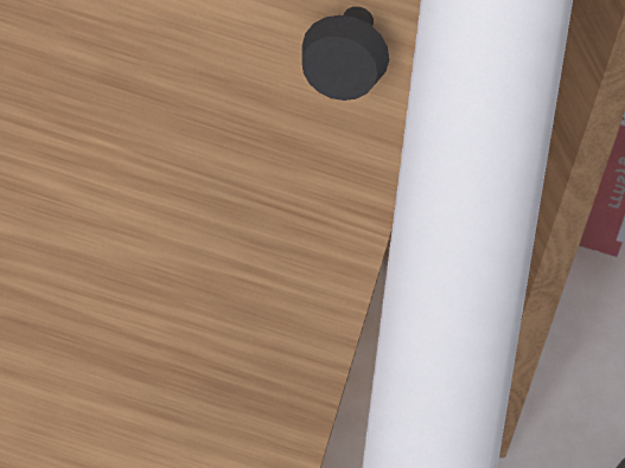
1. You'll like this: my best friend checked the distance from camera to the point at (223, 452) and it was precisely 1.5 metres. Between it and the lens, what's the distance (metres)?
The depth is 1.5 metres.
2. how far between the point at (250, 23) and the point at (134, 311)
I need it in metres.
0.156 metres
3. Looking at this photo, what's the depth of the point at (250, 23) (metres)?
That's 1.367 metres.
